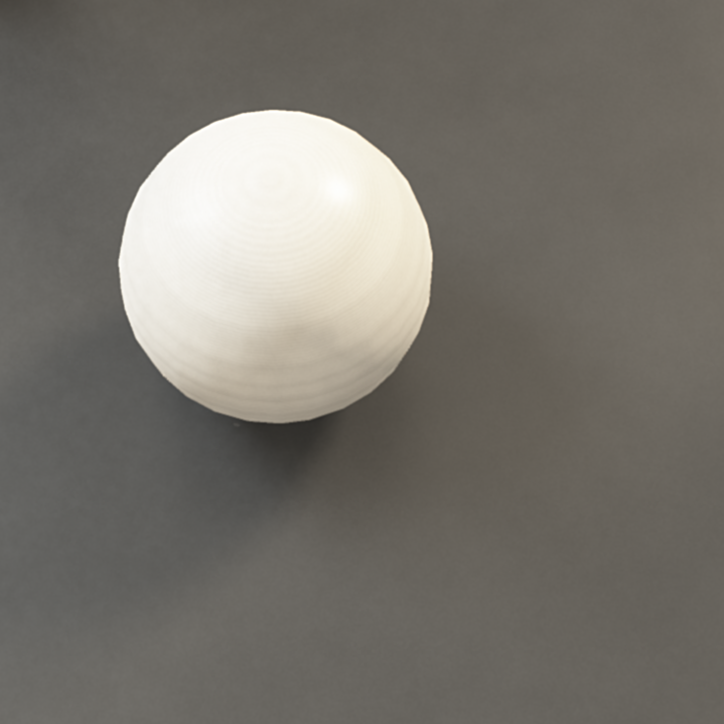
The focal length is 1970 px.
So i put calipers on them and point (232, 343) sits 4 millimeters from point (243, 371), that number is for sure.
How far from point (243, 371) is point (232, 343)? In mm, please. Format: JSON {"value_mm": 4}
